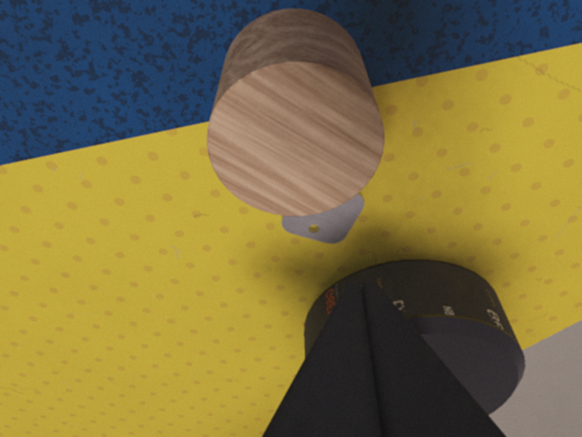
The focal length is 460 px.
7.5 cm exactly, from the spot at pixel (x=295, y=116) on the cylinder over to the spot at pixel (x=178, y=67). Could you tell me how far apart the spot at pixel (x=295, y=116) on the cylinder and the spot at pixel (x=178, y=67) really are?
7.5 cm
